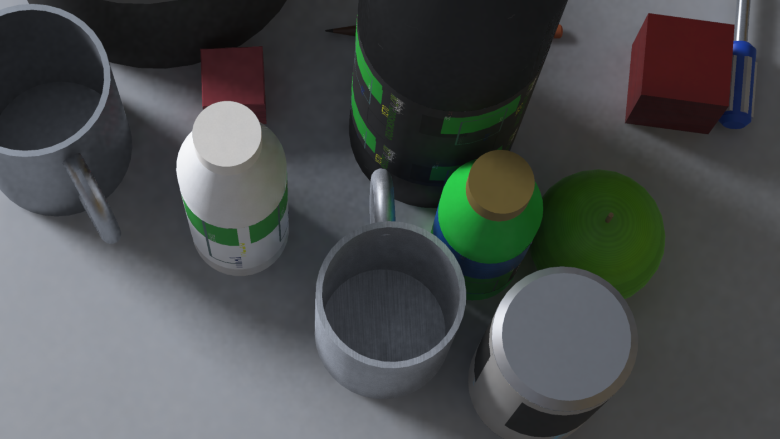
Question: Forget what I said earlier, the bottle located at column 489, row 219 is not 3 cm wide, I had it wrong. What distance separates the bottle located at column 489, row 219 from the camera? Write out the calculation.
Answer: True size ≈ 5.1 cm
Opposite edges: (447, 246), (541, 197)
Apparent size = √((541 - 447)² + (246 - 197)²) = 106 px
Focal length ≈ 1670 px
Depth = focal length · true size / apparent size = 1670 · 5.1 / 106 = 80.3 cm
